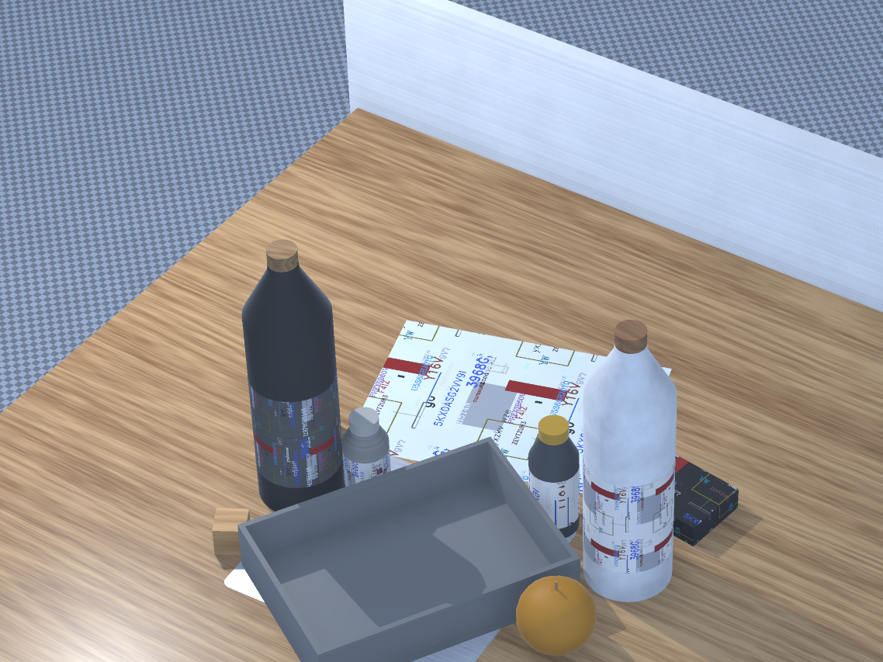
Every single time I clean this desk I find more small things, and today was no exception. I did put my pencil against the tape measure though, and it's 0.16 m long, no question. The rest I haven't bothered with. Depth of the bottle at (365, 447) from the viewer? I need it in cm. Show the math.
True size ≈ 7.3 cm
Endpoints: (362, 407), (368, 478)
Size in pixels = √((368 - 362)² + (478 - 407)²) = 71 px
Focal length ≈ 2940 px
Distance from the camera = focal length · true size / size in pixels = 2940 · 7.3 / 71 = 302.3 cm
